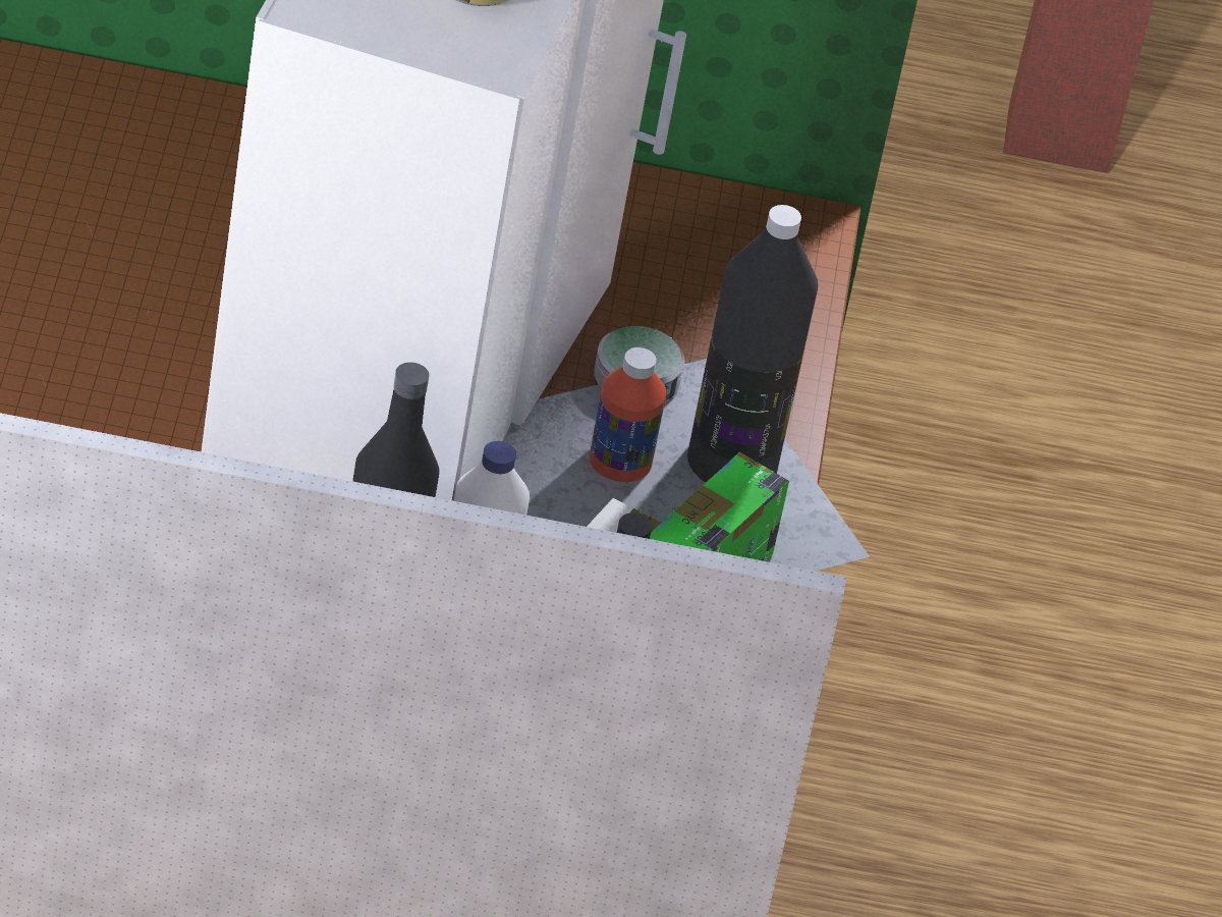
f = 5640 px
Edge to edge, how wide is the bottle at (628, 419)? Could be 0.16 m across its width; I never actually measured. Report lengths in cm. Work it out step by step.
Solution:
Distance: about 531.8 cm
Edges: (598, 408), (659, 420)
Size in the image = sqrt((659 - 598)^2 + (420 - 408)^2) = 62 px
Physical size = distance * size in the image / focal length = 531.8 * 62 / 5640 = 5.8 cm
